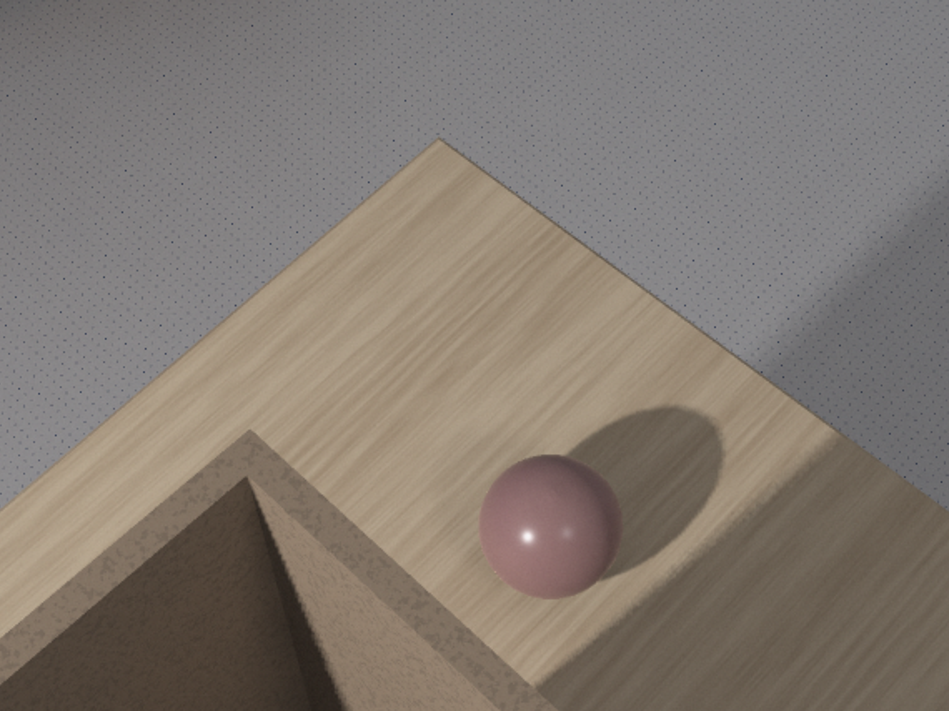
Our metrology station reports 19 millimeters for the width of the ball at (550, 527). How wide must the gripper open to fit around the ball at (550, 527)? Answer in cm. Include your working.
Actual size = 1.9 cm (your figure)
So the width is 1.9 cm.
